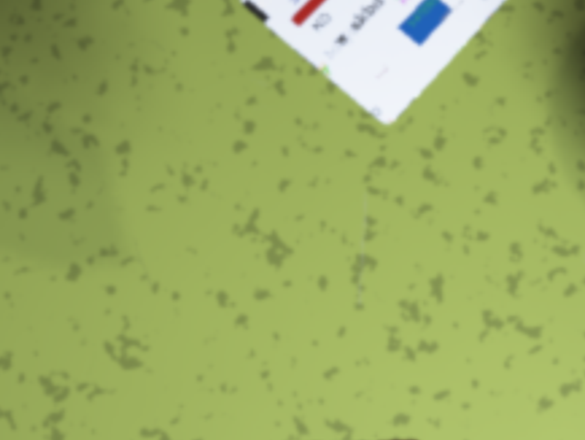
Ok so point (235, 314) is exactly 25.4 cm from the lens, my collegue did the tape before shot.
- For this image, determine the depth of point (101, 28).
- That's 28.2 cm.
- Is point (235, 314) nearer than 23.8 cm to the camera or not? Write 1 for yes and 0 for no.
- 0
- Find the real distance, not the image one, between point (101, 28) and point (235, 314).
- It comes to 9.6 cm.
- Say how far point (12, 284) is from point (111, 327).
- It comes to 3.1 cm.
